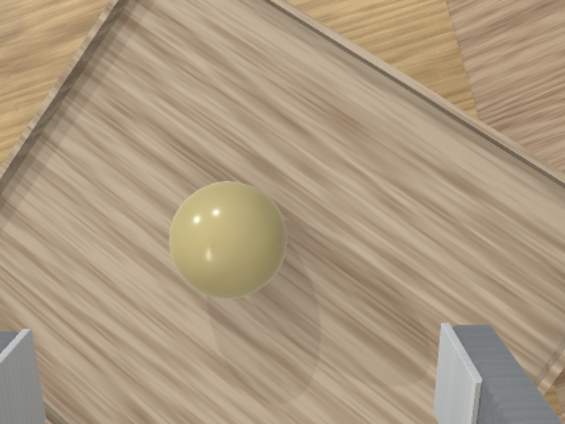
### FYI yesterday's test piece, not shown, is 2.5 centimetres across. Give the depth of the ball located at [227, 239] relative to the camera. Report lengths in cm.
22

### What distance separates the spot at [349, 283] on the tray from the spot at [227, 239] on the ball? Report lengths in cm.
8

